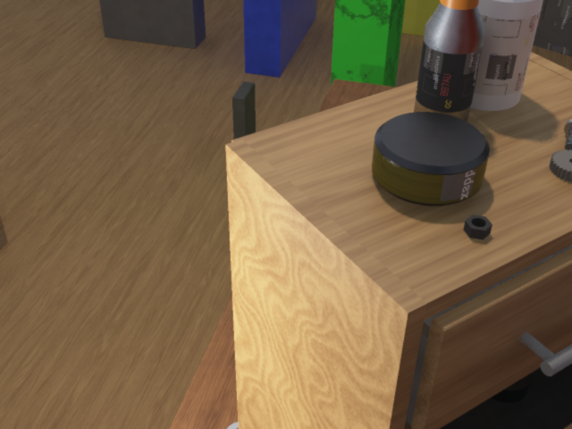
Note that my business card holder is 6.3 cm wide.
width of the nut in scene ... 1.8 cm.
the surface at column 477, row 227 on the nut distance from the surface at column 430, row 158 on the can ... 6 cm.
